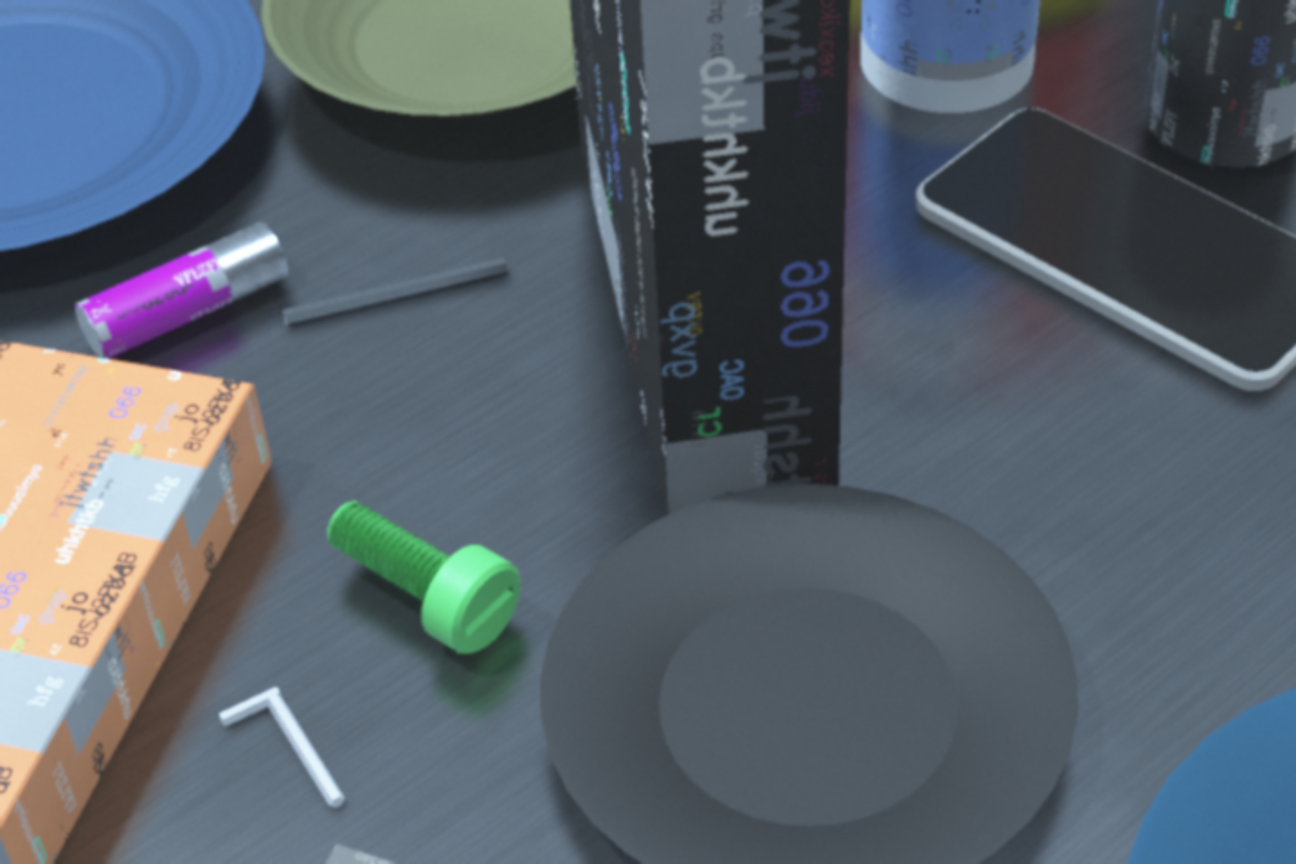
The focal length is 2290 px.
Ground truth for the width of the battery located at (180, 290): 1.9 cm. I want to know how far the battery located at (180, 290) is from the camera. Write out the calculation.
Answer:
Actual size: about 1.9 cm (your figure)
Edges: (170, 263), (194, 317)
Size in the image = sqrt((194 - 170)^2 + (317 - 263)^2) = 59 px
Distance = focal length * actual size / size in the image = 2290 * 1.9 / 59 = 73.7 cm
